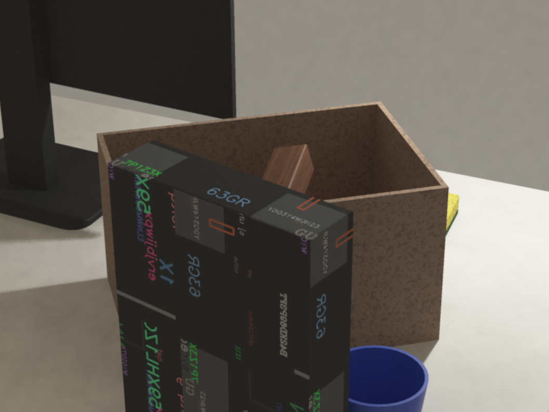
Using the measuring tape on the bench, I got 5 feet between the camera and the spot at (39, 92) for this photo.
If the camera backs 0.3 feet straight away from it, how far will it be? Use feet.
5.3
